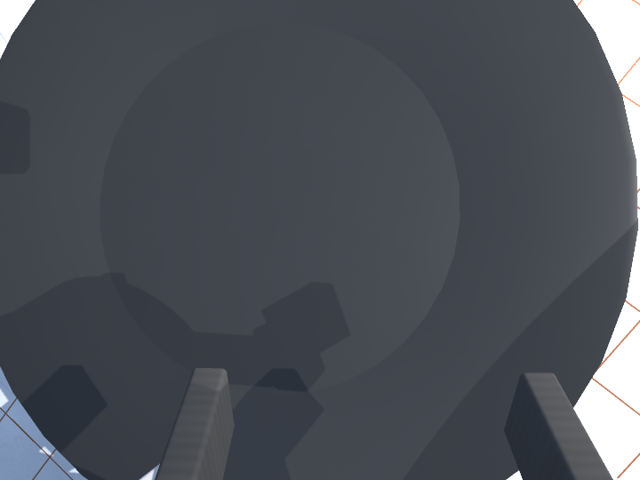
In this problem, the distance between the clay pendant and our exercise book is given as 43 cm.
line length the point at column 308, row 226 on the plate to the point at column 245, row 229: 2.6 cm
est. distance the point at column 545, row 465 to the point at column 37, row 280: 19.7 cm
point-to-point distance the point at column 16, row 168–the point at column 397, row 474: 19.8 cm
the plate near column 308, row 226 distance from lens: 18.4 cm
